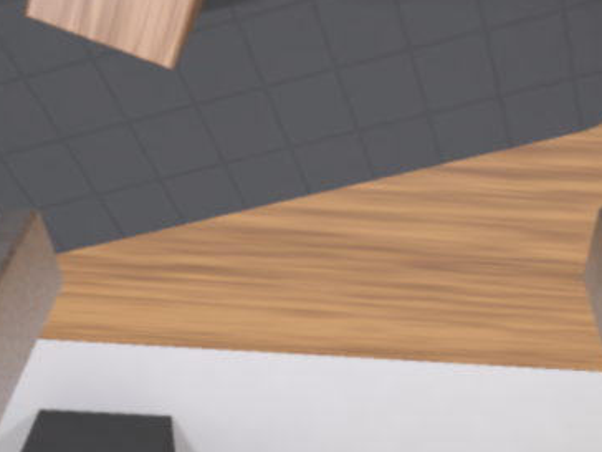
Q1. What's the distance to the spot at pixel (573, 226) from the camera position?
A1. Approx. 278 mm

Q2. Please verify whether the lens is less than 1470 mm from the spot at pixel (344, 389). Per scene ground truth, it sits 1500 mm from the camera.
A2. No

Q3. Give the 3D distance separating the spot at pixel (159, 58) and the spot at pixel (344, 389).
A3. Approx. 1348 mm

